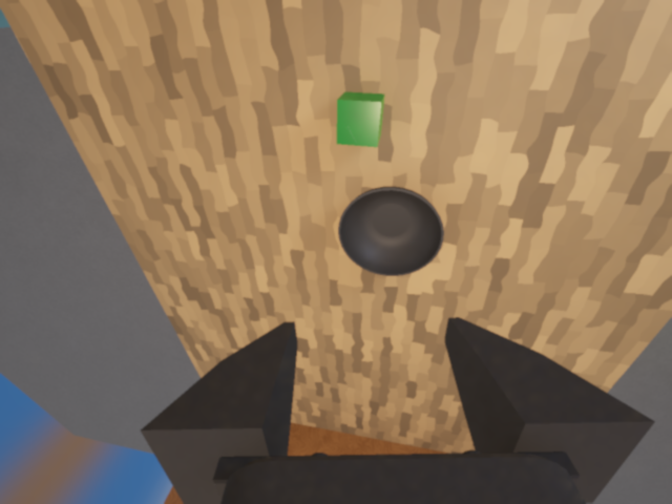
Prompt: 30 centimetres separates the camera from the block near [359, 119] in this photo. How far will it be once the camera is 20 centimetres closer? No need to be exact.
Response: 10 centimetres

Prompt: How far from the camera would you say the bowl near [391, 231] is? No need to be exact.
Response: 41 centimetres

